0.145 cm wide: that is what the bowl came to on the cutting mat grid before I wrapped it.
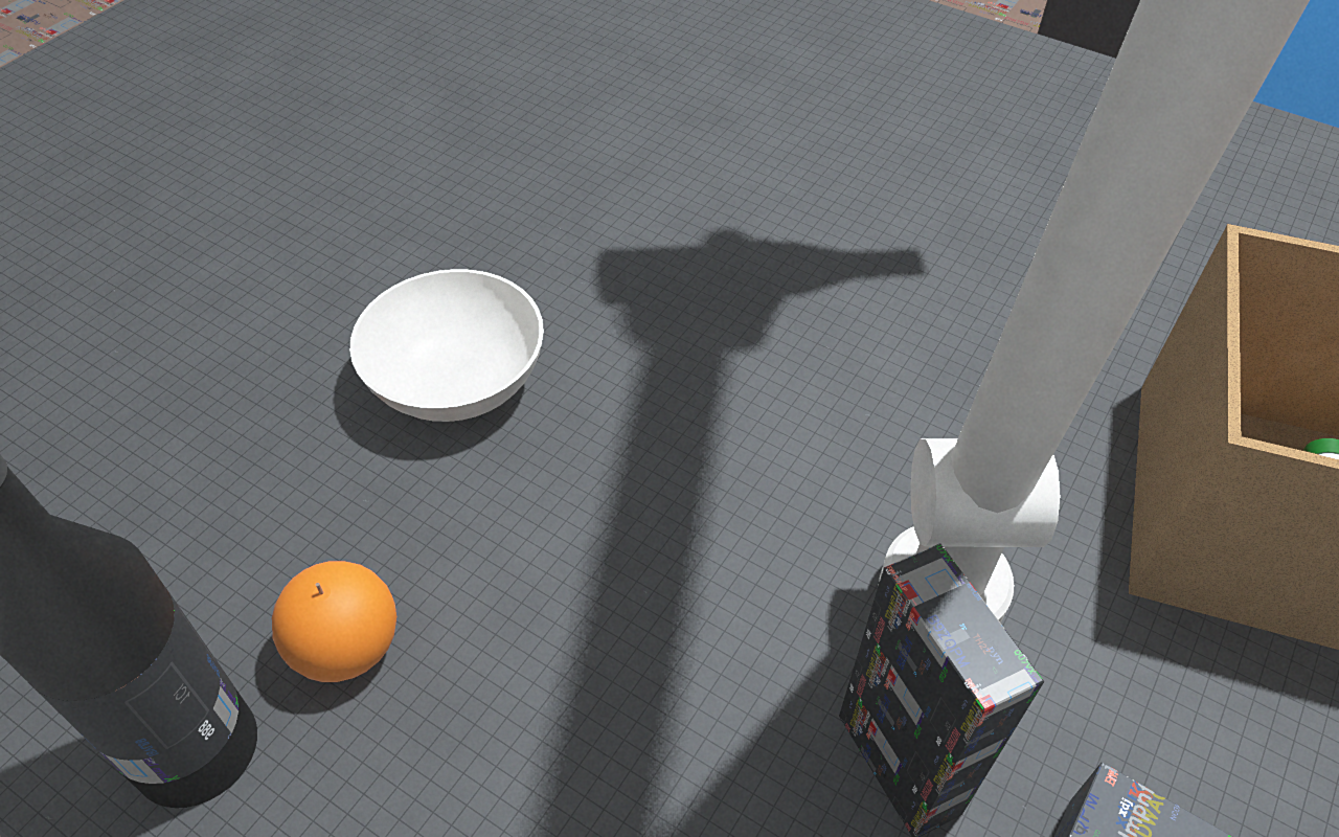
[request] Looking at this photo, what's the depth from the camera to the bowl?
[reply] About 0.886 m.
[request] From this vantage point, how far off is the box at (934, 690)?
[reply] About 0.541 m.
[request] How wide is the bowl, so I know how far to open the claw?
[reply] Roughly 0.145 m. The 0.145 cm figure must have the wrong number or unit.
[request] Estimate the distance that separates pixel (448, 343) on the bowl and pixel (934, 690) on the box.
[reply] About 0.508 m.
